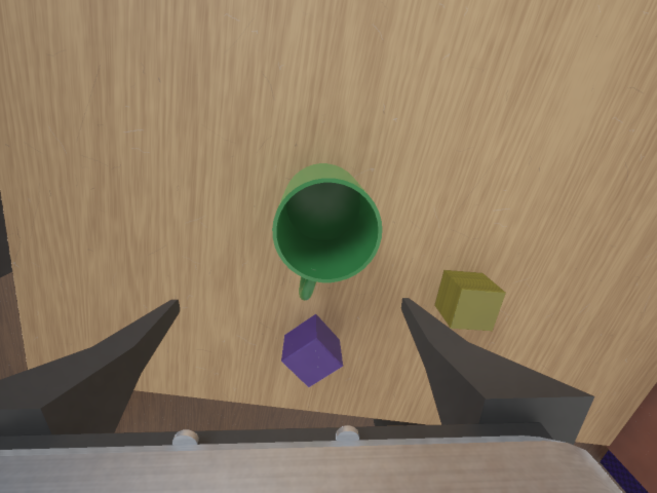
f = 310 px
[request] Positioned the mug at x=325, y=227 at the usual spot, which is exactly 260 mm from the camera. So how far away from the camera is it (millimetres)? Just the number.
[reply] 260
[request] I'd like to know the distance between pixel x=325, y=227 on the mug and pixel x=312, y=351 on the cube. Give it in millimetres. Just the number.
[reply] 106
